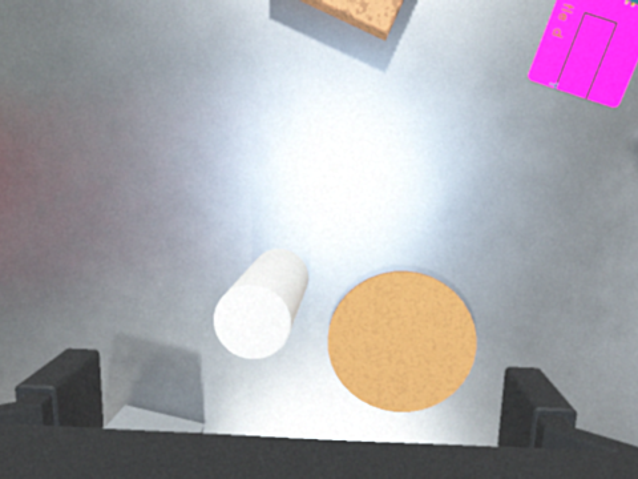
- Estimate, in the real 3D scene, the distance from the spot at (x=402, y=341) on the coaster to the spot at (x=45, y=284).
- 0.232 m.
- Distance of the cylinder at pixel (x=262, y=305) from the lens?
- 0.237 m.
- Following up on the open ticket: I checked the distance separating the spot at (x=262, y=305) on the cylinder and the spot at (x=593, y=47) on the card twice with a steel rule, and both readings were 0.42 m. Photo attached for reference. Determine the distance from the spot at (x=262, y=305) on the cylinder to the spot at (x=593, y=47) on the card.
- 0.42 m.
